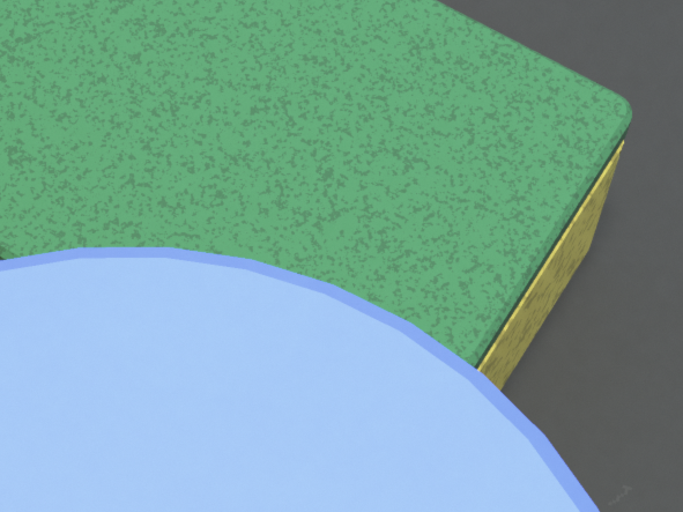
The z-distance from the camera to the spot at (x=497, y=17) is 0.356 metres.
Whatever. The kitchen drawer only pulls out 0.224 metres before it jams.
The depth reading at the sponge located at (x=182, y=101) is 0.297 metres.
